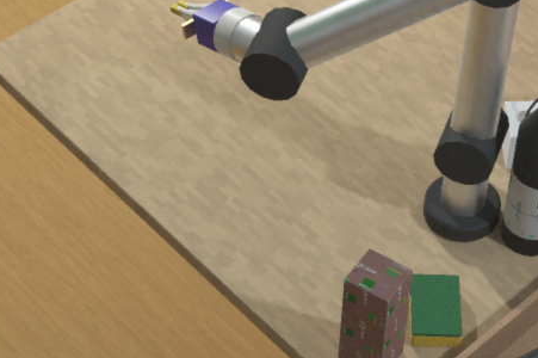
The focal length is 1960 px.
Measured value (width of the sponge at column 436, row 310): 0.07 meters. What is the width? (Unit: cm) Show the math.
Physical size ≈ 7.0 cm (as stated)
Answer: 7.0 cm
